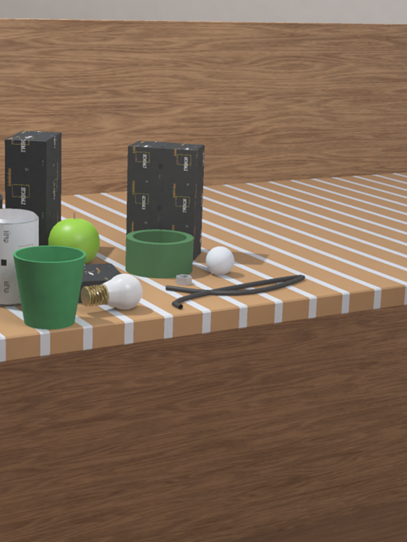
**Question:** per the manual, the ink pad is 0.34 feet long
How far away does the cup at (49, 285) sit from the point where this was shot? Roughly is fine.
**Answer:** About 4 feet

